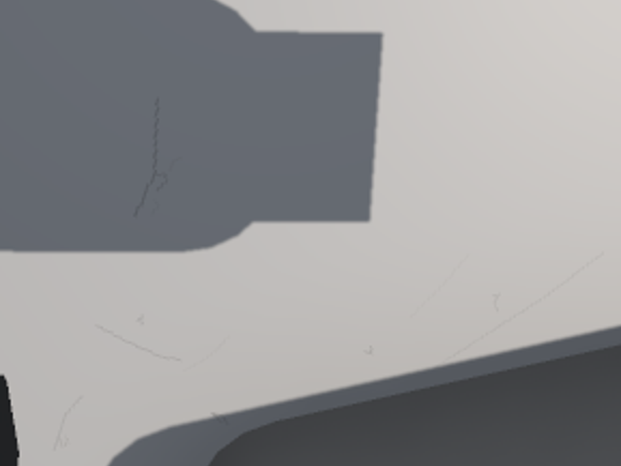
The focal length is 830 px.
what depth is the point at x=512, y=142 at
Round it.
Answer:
0.17 metres.
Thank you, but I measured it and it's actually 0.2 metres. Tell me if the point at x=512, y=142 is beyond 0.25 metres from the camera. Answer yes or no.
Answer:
No.
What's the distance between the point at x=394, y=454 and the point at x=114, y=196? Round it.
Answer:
0.09 metres.
